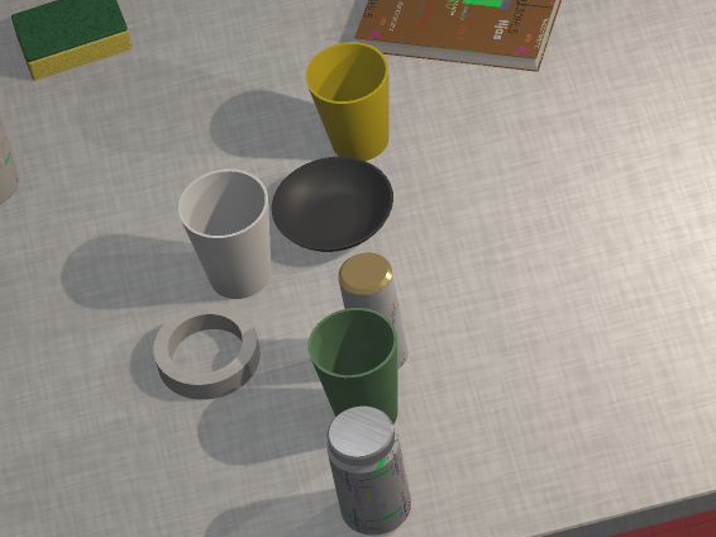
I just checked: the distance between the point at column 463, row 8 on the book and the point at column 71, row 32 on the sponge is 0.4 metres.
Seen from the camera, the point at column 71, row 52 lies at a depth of 4 metres.
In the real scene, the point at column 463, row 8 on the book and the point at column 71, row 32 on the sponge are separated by 0.4 metres, point to point.
